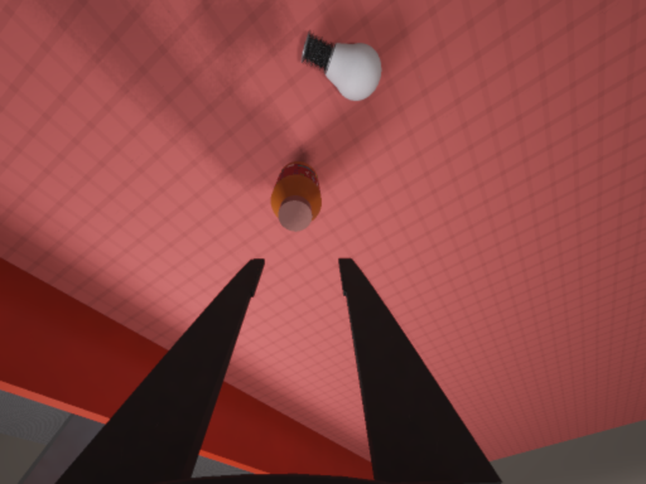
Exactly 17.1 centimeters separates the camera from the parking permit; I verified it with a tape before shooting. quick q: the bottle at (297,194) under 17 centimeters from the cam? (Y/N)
N
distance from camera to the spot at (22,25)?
20.4 centimeters
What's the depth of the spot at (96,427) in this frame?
155.8 centimeters
